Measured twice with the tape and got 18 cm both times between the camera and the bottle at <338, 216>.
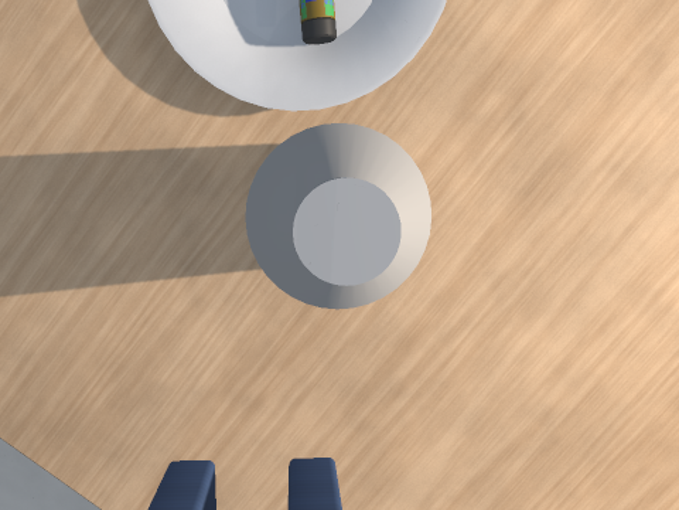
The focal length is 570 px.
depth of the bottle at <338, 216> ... 18 cm
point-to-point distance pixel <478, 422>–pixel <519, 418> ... 2.8 cm
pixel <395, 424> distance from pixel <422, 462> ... 3.4 cm
